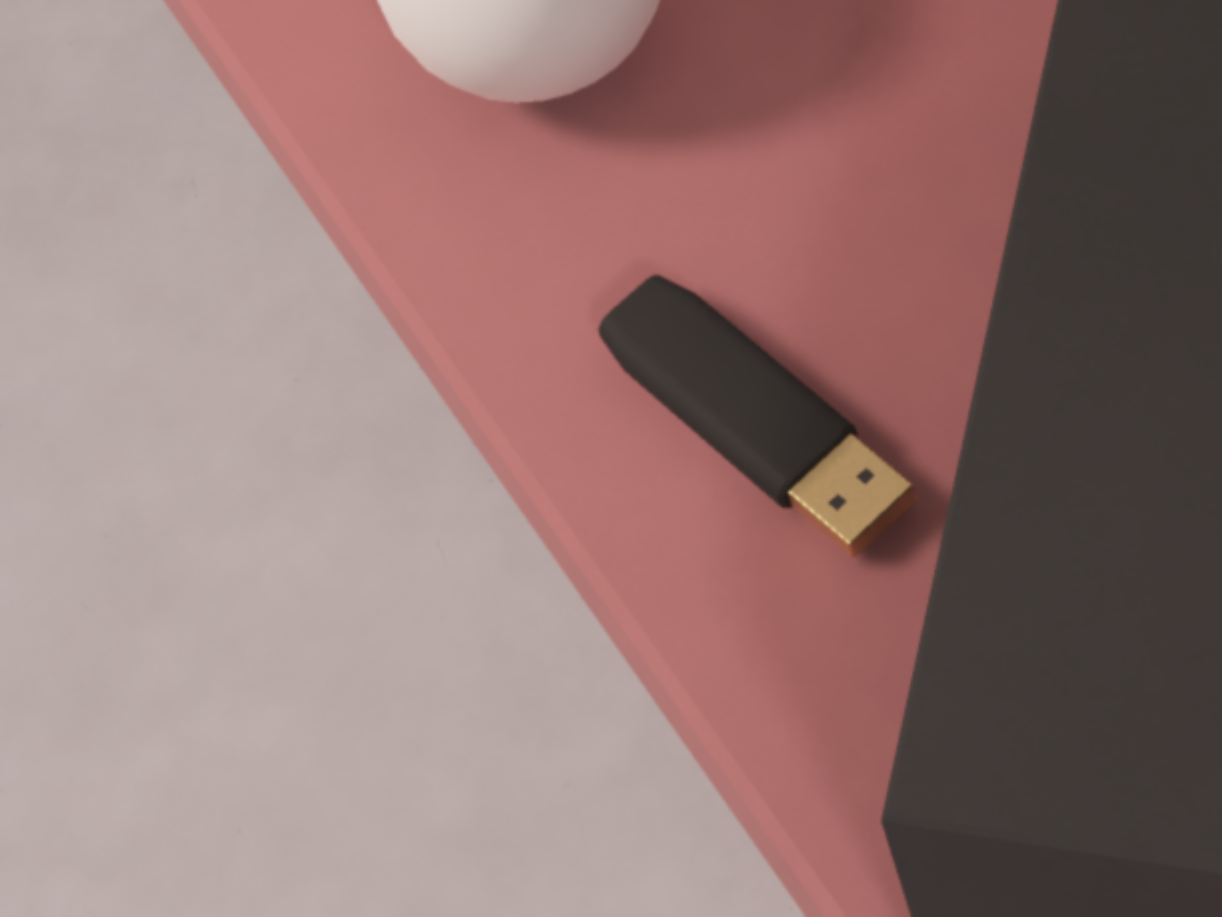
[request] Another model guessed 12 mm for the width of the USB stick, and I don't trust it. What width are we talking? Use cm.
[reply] about 1.4 cm
